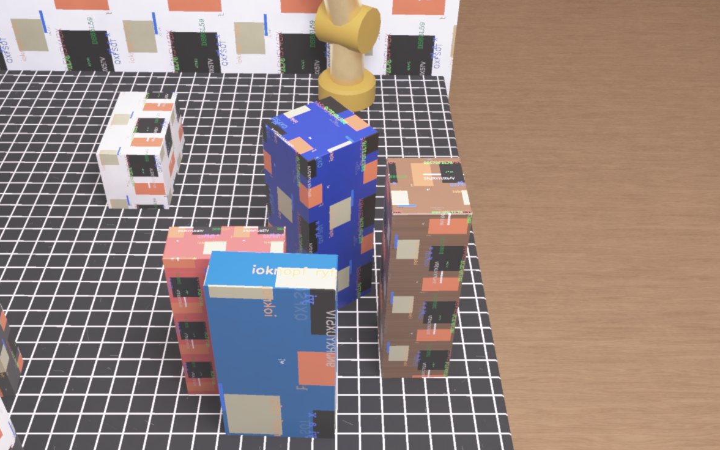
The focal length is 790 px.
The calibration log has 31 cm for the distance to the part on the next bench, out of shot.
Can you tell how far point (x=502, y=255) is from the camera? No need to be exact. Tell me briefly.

Approximately 225 cm.

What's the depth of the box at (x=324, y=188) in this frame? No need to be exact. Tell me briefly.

I'd say 70 cm.

